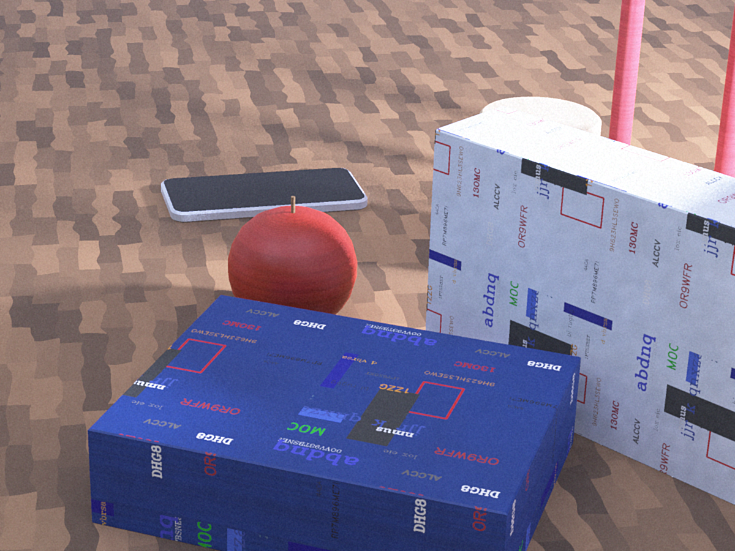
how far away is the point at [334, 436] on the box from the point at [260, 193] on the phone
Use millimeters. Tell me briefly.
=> Roughly 427 mm.
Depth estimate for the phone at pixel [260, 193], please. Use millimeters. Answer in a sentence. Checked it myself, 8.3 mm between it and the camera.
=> 8.3 mm can't be right. It looks like about 1183 mm.
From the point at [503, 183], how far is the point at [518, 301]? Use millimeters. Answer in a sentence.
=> The distance is about 67 mm.
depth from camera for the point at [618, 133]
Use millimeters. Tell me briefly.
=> 1179 mm from the camera.
